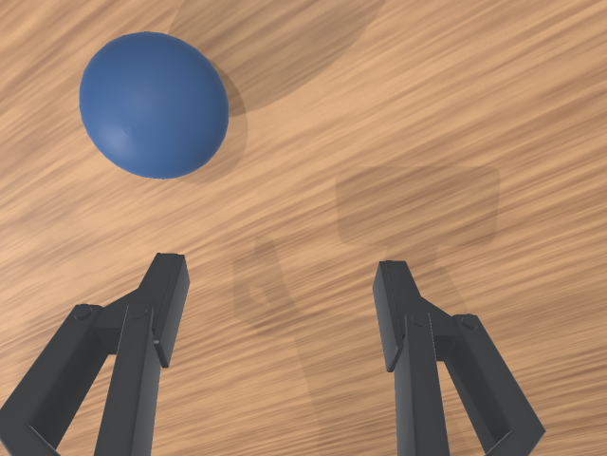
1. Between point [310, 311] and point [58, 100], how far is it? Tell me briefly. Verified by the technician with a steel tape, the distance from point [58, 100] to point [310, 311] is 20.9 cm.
Using the given value, 20.9 cm.
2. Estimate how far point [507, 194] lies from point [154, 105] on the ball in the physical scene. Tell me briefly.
Straight line: 20 cm.
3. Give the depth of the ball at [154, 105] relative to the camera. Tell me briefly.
16.1 cm.
